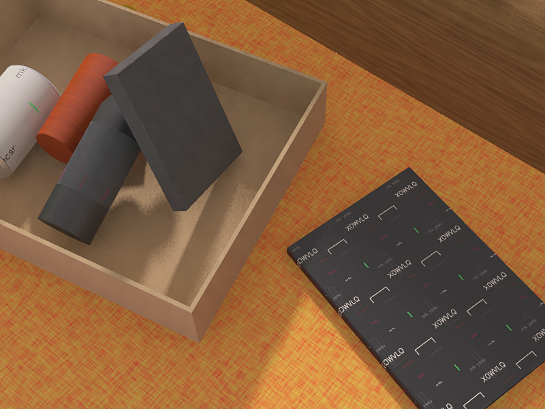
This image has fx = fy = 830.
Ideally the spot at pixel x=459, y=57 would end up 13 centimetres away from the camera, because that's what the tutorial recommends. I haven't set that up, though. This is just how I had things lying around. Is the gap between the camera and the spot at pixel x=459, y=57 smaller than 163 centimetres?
Yes
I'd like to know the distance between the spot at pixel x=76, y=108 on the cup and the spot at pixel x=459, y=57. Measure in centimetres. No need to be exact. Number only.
57
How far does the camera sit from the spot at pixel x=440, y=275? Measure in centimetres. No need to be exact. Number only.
85
